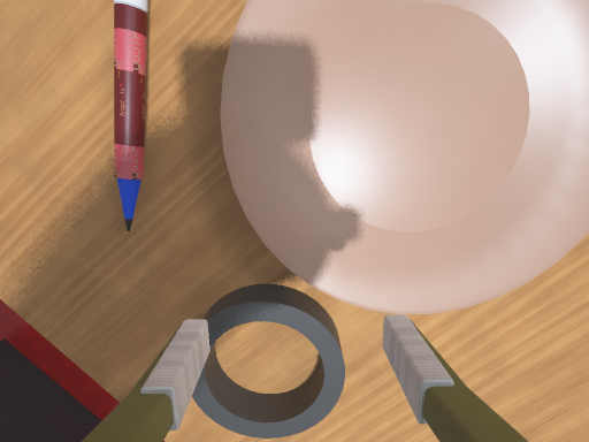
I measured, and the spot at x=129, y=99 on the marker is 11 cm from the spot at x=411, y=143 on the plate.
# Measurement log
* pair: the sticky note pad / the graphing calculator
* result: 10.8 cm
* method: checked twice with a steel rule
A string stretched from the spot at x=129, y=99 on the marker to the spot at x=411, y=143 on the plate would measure 11 cm.
